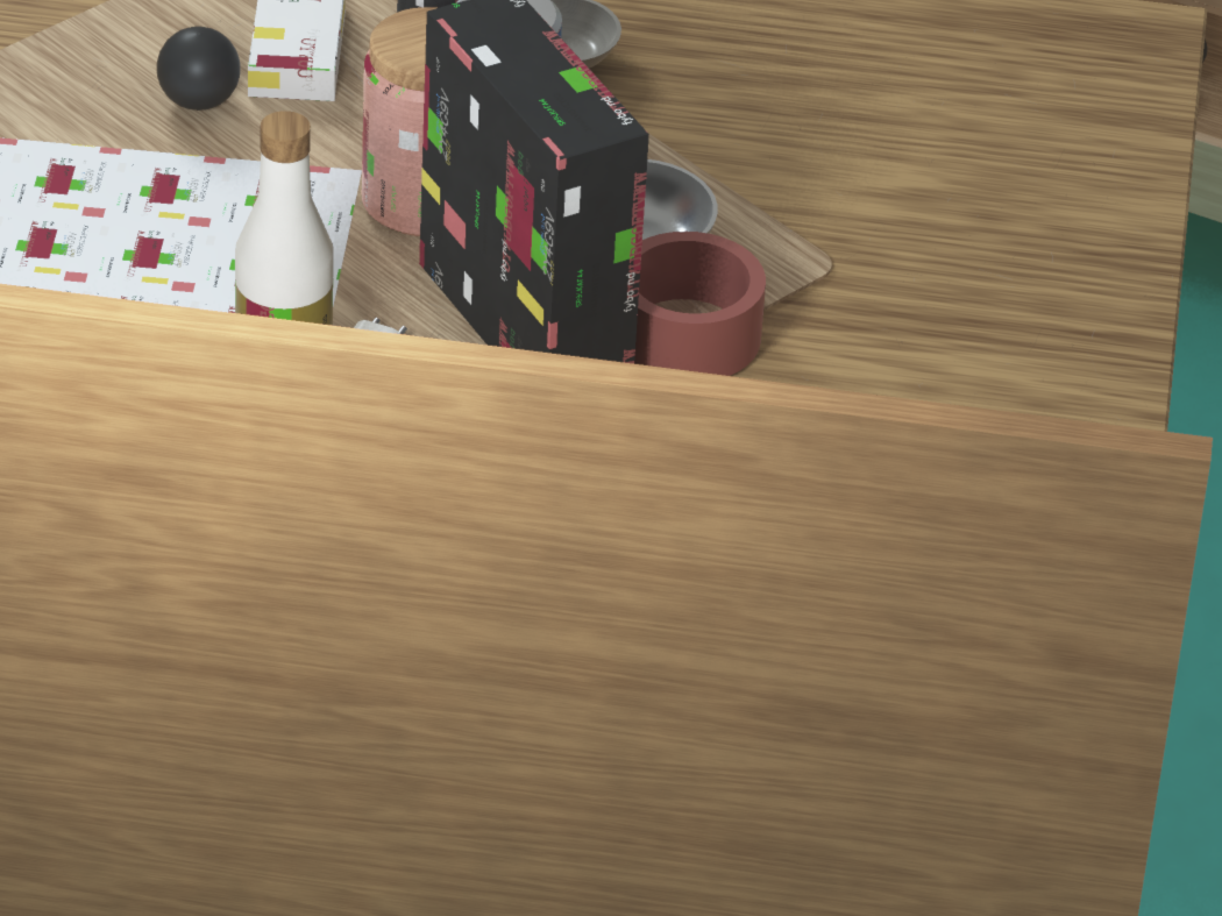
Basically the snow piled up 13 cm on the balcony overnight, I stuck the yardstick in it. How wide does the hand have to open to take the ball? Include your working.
Depth ≈ 342.0 cm
Edge pixels: (156, 68), (240, 68)
Size in pixels = 240 - 156 = 84 px
Focal length ≈ 5090 px
Physical size = depth * size in pixels / focal length = 342.0 * 84 / 5090 = 5.6 cm
